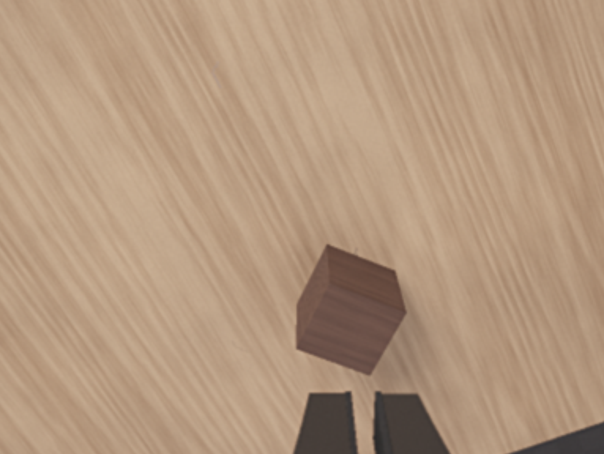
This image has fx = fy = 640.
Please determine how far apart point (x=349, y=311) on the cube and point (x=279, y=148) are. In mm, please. It comes to 52mm.
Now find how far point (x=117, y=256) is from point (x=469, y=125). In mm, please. Around 117mm.
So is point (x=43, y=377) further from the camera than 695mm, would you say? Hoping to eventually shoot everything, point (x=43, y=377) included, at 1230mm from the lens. no
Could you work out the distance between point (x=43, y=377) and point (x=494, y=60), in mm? roughly 183mm
